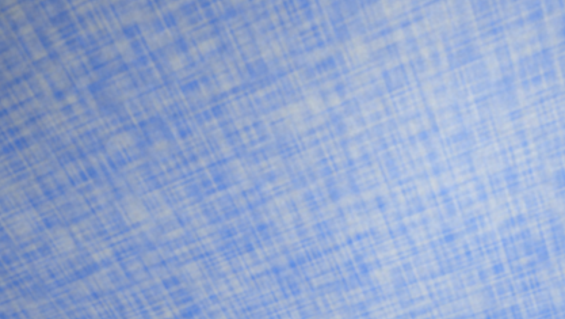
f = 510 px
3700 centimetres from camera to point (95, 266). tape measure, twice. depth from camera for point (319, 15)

13.1 centimetres

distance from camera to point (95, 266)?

That 3700 centimetres doesn't fit this picture. I'd estimate 15.5 centimetres.

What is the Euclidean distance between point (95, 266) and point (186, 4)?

8.3 centimetres

